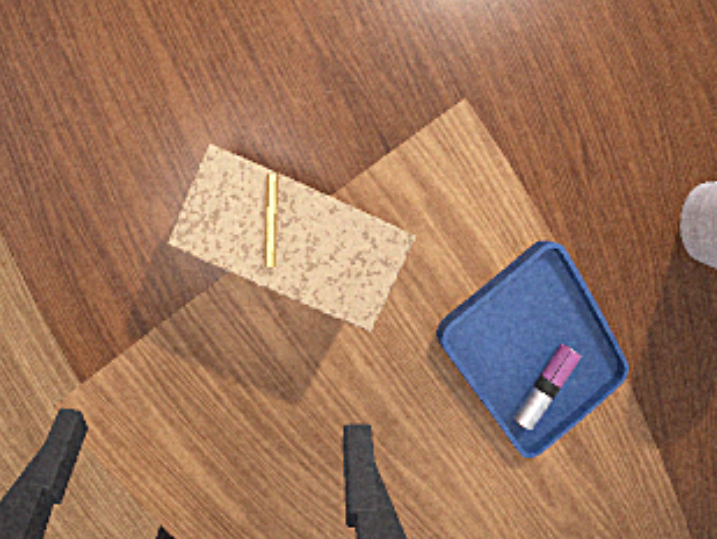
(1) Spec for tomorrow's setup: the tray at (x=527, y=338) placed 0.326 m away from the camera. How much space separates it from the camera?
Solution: ~0.28 m
